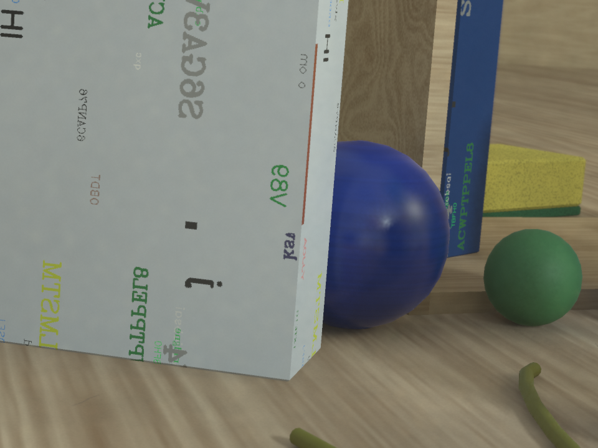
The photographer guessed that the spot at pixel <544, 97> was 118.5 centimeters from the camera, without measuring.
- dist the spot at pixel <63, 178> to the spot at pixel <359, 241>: 11 centimeters.
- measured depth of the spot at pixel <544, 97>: 227.8 centimeters.
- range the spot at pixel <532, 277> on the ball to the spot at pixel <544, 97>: 175.8 centimeters.
